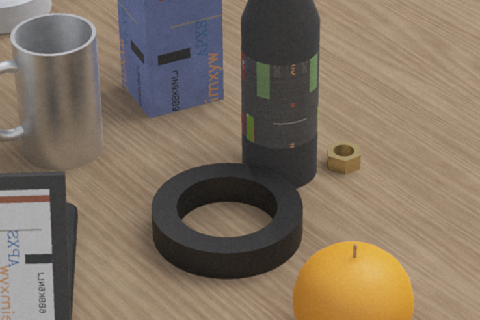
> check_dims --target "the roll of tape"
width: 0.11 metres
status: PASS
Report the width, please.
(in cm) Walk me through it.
Physical size = 11.0 cm (your figure)
No estimate is needed, so the answer is 11.0 cm.
